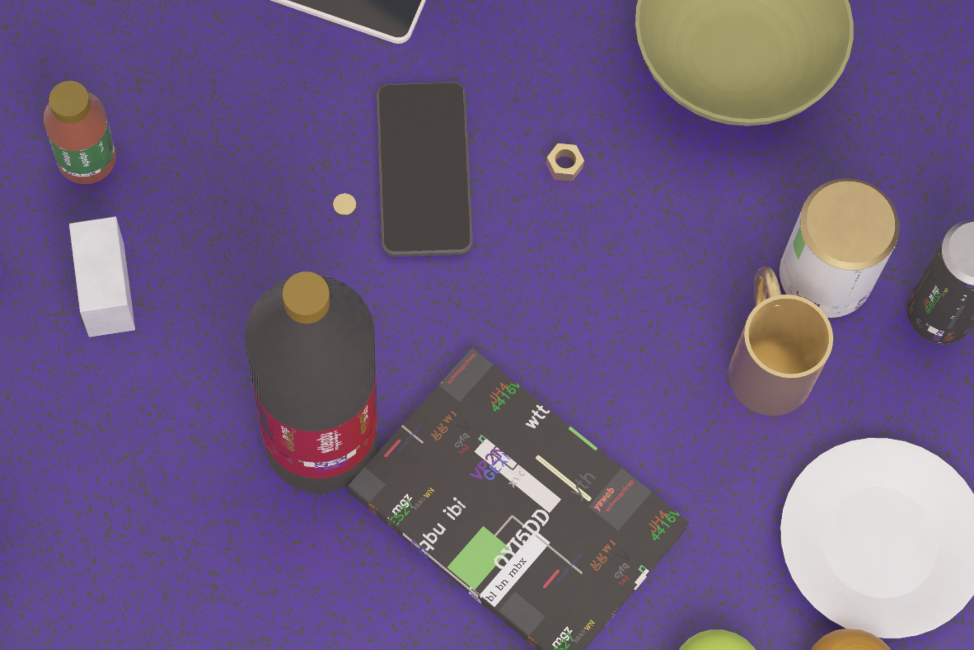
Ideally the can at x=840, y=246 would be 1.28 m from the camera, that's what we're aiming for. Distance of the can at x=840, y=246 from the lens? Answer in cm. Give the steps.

Actual size: about 10.4 cm
Edge pixels: (809, 300), (870, 184)
Size in pixels = sqrt((870 - 809)^2 + (300 - 184)^2) = 131 px
Focal length: about 2350 px
Depth = focal length * actual size / size in pixels = 2350 * 10.4 / 131 = 186.6 cm
